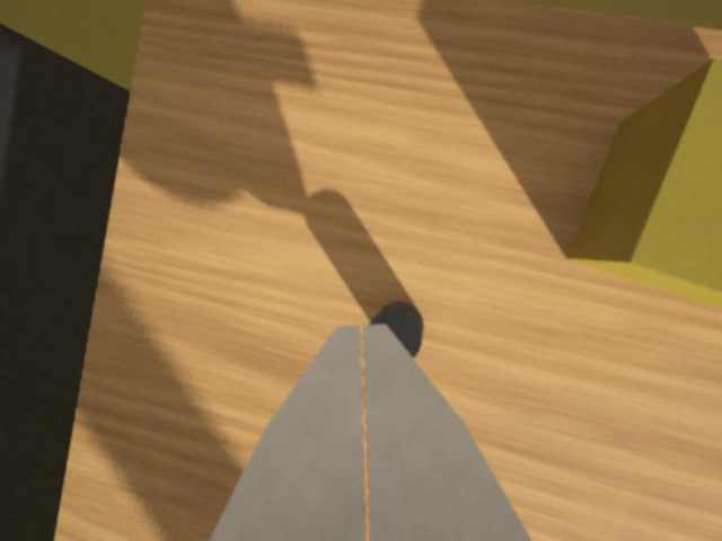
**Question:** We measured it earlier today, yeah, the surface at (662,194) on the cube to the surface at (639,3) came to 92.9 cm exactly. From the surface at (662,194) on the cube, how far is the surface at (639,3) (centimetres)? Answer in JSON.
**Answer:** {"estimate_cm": 92.9}

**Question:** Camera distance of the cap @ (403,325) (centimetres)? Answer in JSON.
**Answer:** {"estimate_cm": 15.4}

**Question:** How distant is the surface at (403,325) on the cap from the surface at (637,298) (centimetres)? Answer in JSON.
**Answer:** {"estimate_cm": 9.6}

